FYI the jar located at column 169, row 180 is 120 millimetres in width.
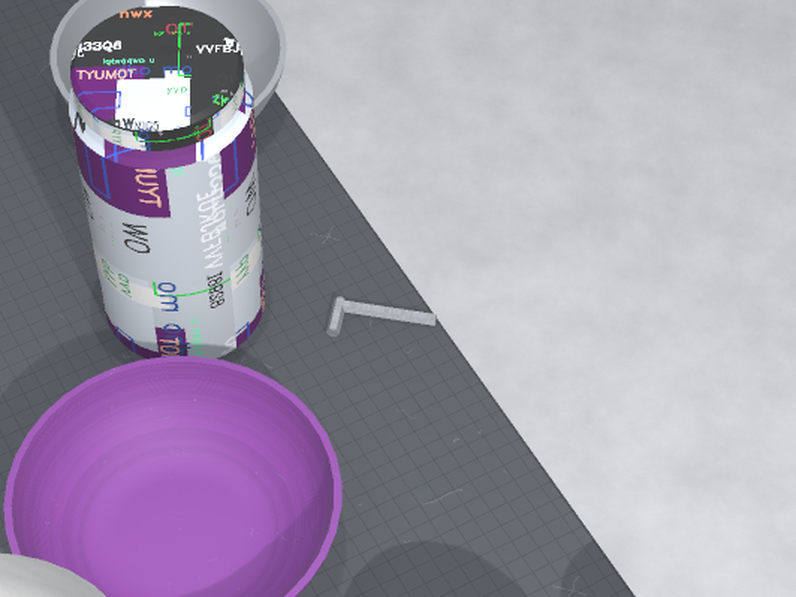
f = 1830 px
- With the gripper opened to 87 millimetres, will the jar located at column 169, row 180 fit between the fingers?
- no
